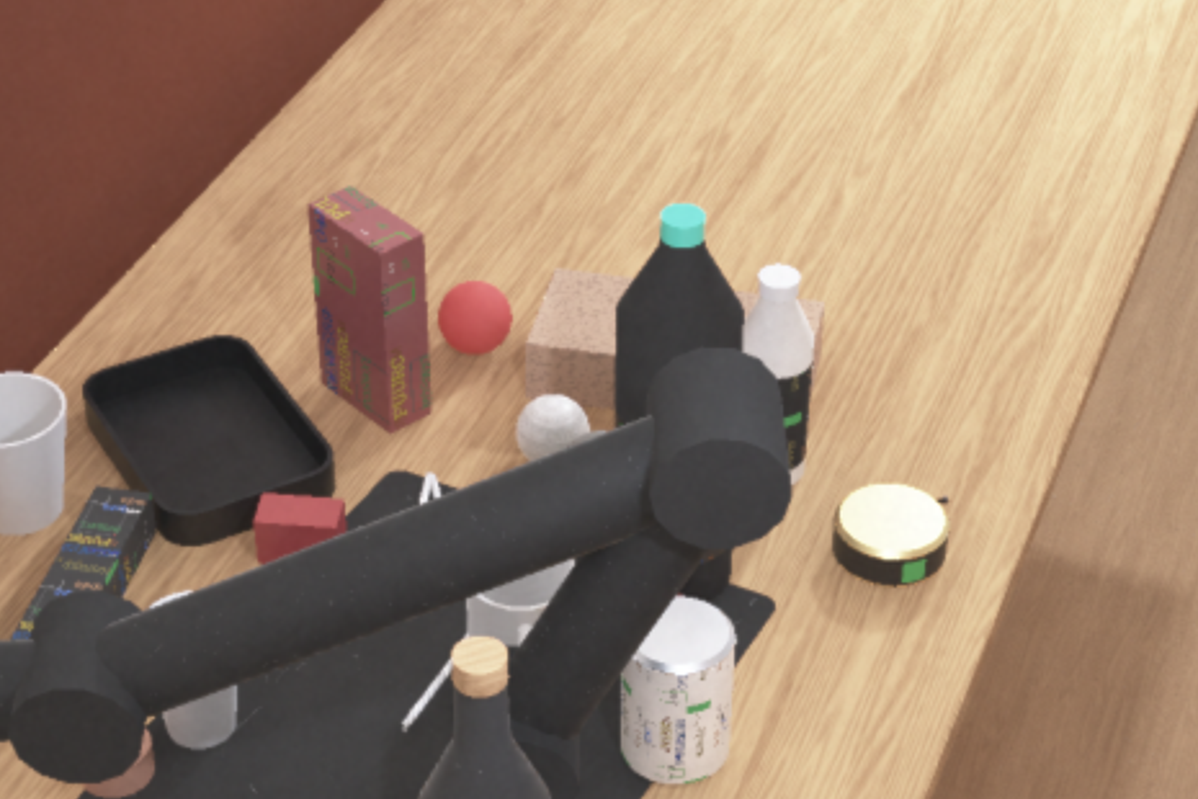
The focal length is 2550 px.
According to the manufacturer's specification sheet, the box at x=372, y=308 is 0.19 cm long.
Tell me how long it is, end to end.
0.19 cm can't be right. It looks like about 0.19 m.
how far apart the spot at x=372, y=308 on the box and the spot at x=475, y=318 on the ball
0.13 m
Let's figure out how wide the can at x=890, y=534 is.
0.08 m
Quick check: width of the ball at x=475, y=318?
0.06 m
